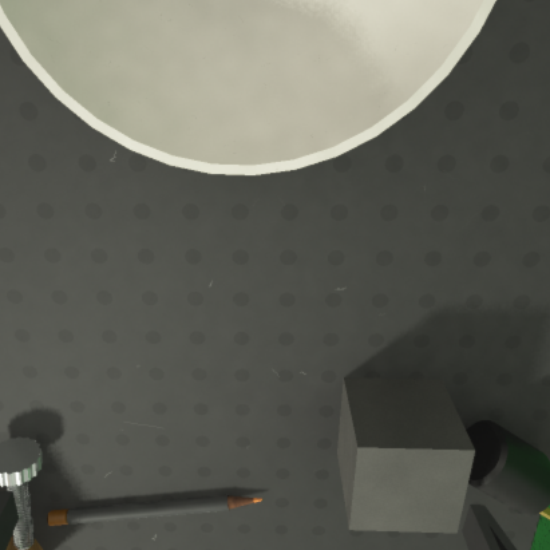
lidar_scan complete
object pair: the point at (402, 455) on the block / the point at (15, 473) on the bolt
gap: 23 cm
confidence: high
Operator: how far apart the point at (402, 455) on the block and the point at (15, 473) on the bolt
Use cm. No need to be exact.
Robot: 23 cm
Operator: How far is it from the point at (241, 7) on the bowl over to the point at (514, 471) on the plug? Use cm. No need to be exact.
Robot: 29 cm
